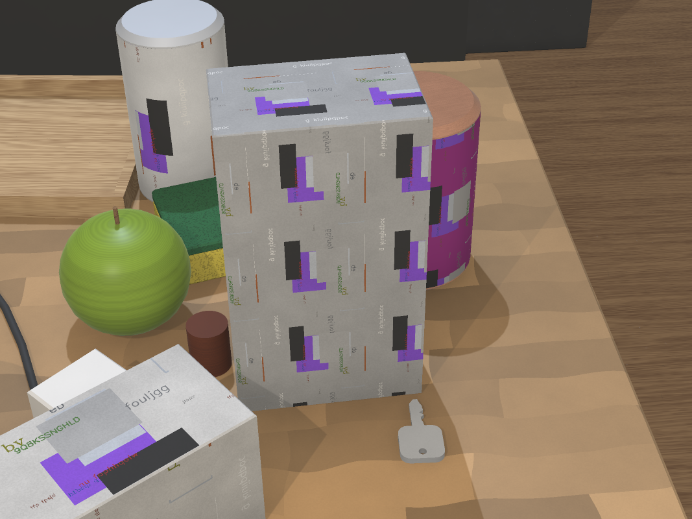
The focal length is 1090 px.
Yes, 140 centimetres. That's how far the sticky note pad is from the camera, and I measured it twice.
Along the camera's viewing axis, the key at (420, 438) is 54.3 centimetres out.
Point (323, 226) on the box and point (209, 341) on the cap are 10.9 centimetres apart.
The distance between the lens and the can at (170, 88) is 65.5 centimetres.
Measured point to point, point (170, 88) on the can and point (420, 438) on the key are 26.4 centimetres apart.
